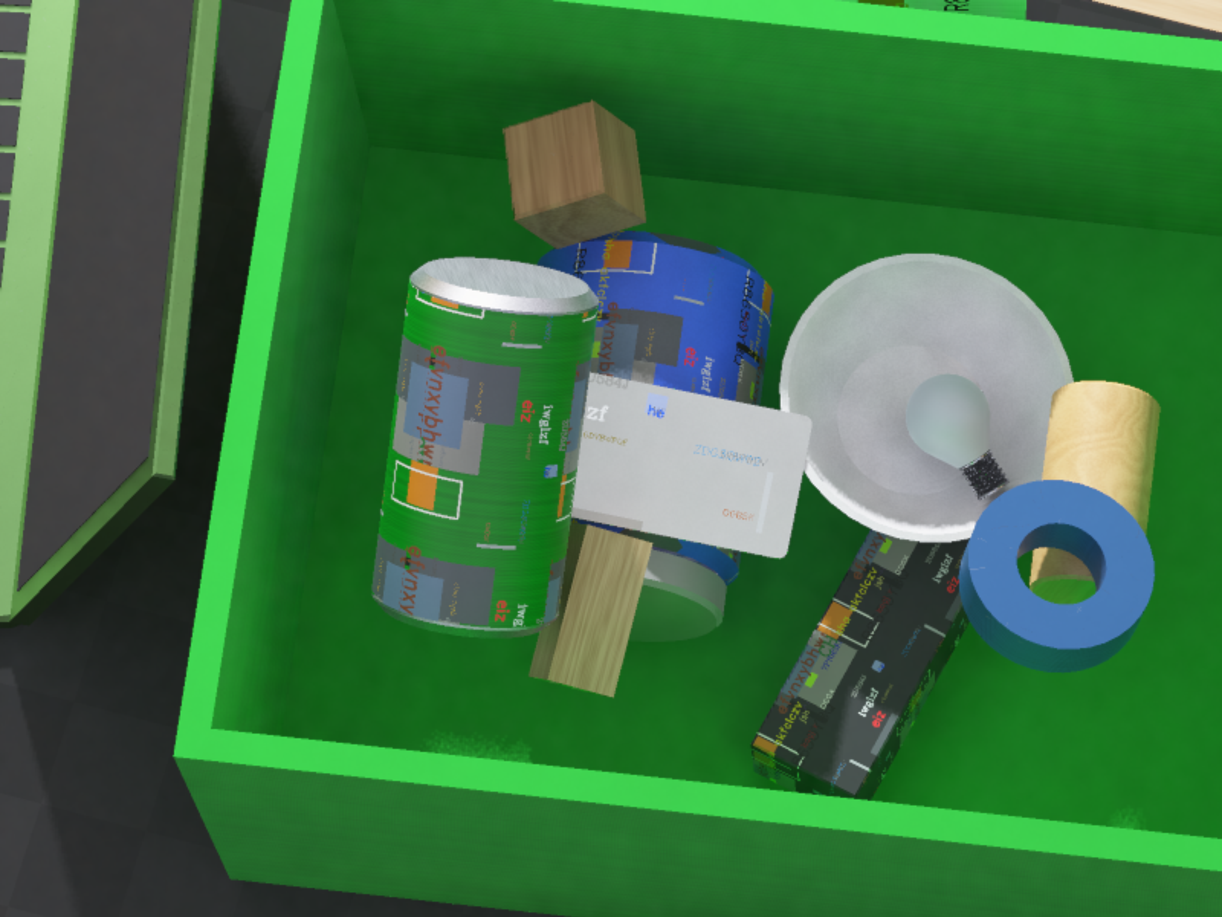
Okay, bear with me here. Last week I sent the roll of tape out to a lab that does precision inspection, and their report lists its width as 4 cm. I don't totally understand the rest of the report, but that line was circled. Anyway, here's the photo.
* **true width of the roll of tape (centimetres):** 4
